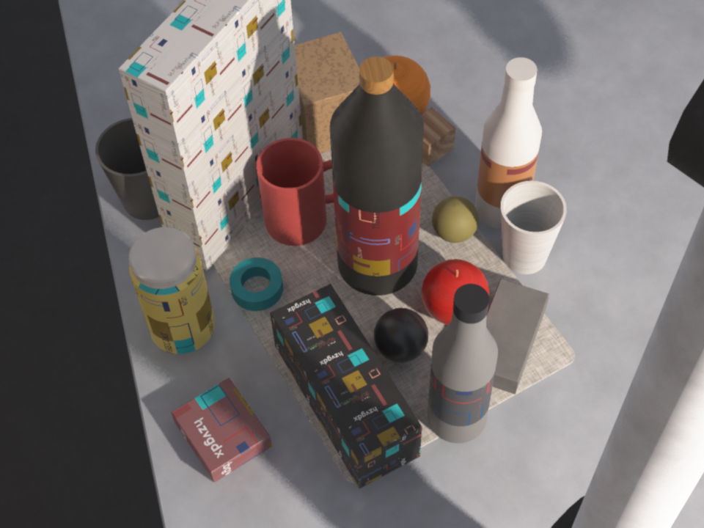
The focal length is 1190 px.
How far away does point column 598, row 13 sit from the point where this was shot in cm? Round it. 150 centimeters
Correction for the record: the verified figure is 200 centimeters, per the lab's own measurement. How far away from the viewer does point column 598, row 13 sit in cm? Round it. 200 centimeters
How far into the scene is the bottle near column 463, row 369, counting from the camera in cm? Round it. 141 centimeters
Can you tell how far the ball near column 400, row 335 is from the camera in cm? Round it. 159 centimeters
